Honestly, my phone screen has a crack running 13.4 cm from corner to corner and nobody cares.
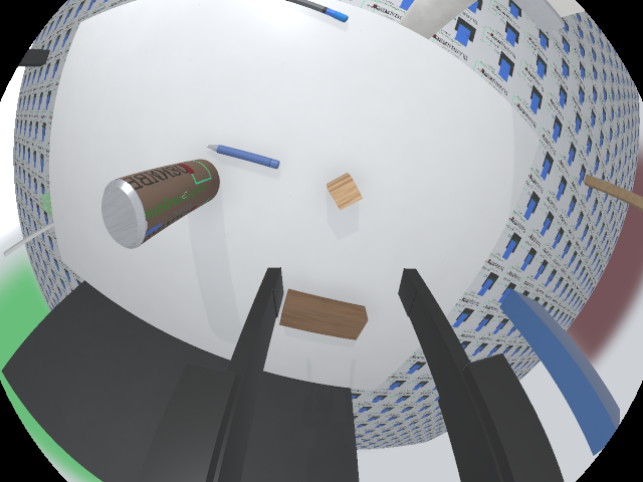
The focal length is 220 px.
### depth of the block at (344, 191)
20.8 cm

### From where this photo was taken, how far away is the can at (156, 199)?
12.1 cm

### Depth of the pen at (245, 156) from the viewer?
20.8 cm

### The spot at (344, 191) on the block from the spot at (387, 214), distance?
6.8 cm

